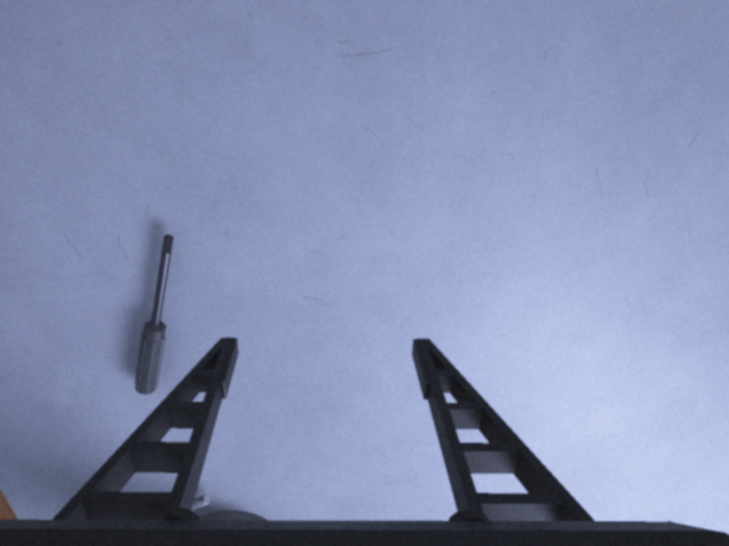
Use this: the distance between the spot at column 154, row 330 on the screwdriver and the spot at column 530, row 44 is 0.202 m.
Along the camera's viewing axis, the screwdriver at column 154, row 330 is 0.225 m out.
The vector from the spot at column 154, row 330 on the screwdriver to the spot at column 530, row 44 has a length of 0.202 m.
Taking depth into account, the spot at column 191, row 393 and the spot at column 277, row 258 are 0.148 m apart.
